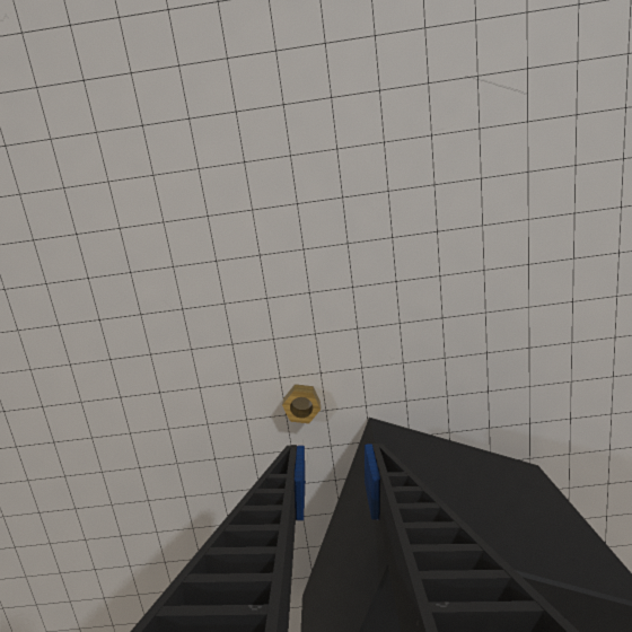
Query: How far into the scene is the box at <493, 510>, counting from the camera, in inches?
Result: 5
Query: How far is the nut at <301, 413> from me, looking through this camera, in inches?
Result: 6.3
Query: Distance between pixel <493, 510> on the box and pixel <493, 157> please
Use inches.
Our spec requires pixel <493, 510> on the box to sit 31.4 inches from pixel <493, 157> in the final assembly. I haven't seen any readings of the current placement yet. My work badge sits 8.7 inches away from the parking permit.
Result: 4.5
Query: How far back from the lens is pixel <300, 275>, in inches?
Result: 5.9
